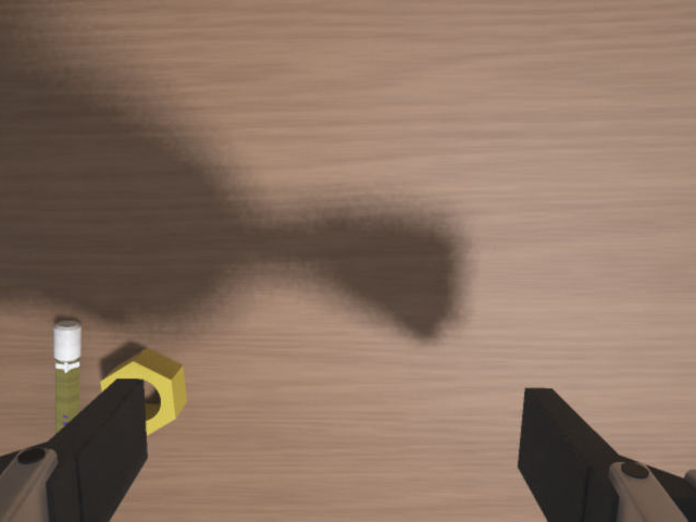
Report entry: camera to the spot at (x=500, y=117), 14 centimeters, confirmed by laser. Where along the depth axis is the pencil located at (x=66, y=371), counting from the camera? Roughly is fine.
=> About 15 centimeters.
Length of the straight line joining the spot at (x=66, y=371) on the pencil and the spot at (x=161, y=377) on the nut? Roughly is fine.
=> About 3 centimeters.
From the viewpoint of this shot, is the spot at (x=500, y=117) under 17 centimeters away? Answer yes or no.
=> Yes.
